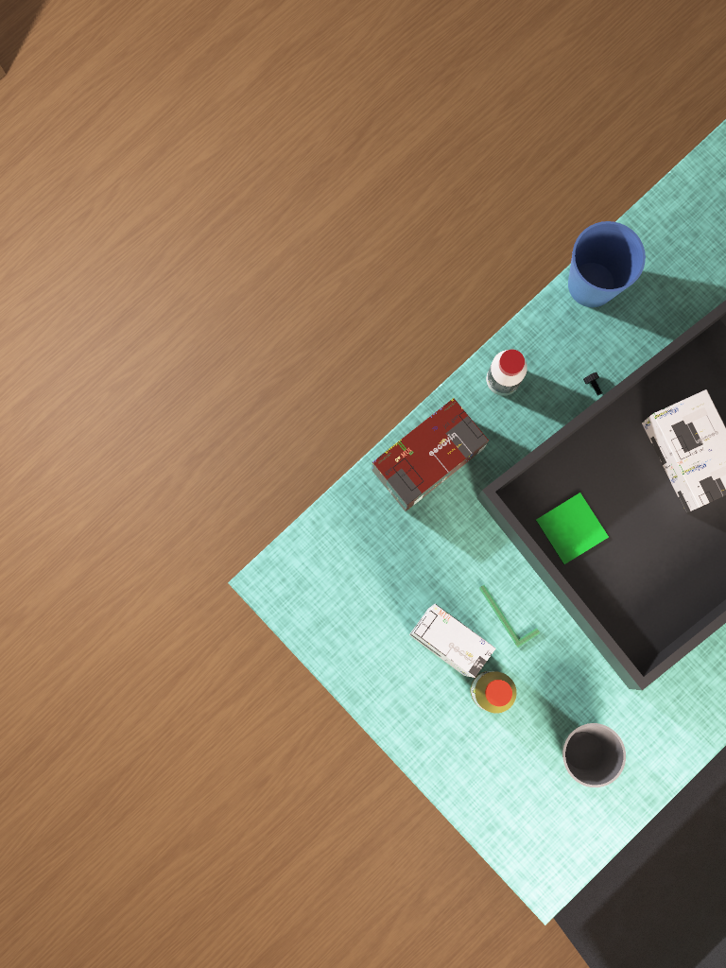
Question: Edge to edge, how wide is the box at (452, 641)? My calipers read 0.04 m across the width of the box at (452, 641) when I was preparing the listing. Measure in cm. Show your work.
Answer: Physical size ≈ 4.0 cm, as given
So the width is 4.0 cm.
